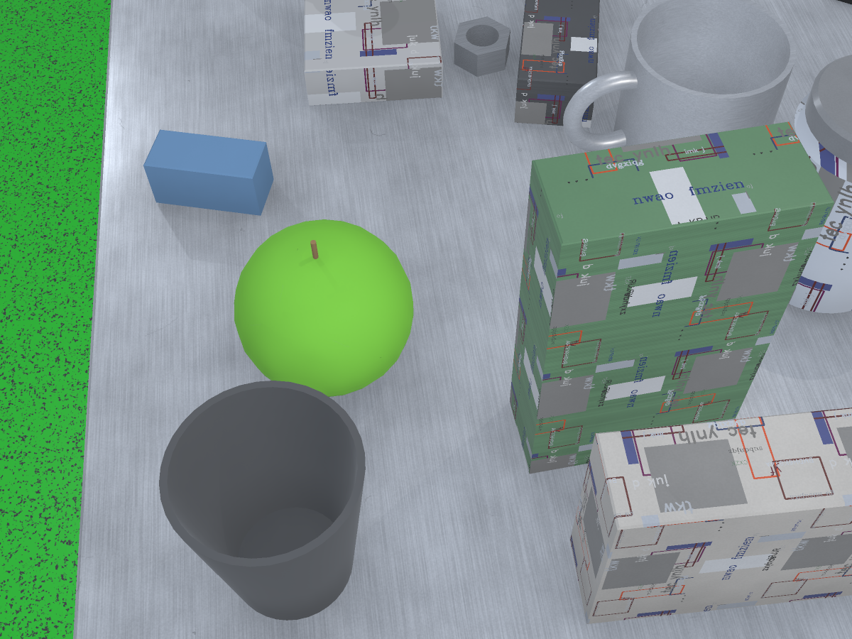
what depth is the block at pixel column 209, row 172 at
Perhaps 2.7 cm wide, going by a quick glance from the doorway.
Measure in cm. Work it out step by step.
Physical size ≈ 4.0 cm
Opposite edges: (204, 208), (213, 136)
Apparent size = sqrt((213 - 204)^2 + (208 - 136)^2) = 73 px
Focal length ≈ 1020 px
Distance = focal length * physical size / apparent size = 1020 * 4.0 / 73 = 55.9 cm
